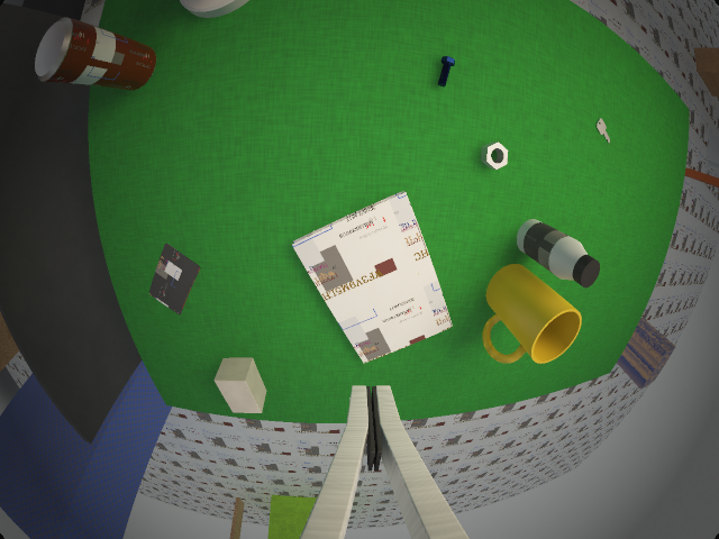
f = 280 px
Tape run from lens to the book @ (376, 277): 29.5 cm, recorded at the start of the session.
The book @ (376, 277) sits 29.5 cm from the camera.
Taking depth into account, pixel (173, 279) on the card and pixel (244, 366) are 14.4 cm apart.
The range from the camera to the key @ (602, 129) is 23.8 cm.
